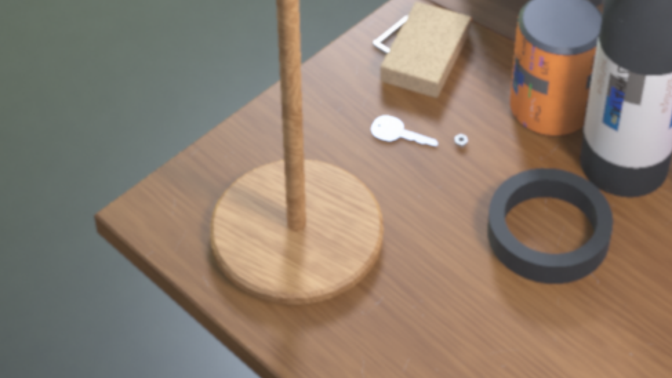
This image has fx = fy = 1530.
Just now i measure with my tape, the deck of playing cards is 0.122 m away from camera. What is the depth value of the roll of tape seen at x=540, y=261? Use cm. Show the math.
True size ≈ 10.1 cm
Opposite edges: (487, 226), (611, 226)
Size in pixels = 611 - 487 = 124 px
Depth = focal length × true size / size in pixels = 1530 × 10.1 / 124 = 124.6 cm
